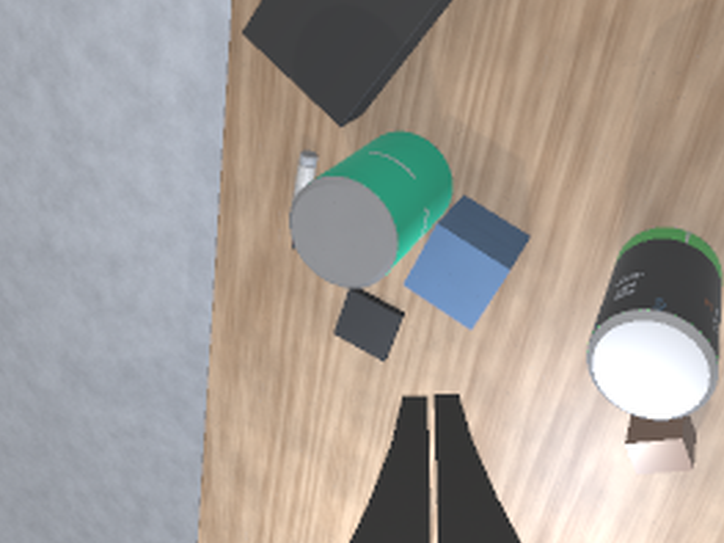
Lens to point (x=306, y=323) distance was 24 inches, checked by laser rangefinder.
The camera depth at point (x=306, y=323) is 24 inches.
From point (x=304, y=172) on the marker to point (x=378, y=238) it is 5 inches.
